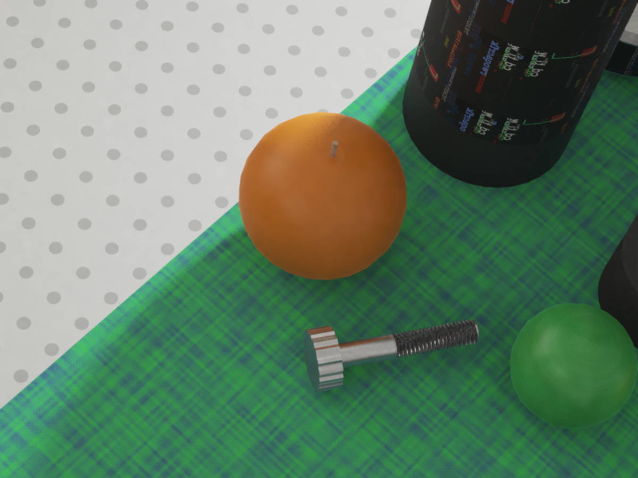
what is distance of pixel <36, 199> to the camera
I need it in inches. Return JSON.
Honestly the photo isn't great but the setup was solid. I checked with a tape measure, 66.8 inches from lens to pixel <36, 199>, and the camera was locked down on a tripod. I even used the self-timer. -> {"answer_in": 66.8}
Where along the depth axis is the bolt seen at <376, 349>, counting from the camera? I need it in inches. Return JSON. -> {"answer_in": 25.2}
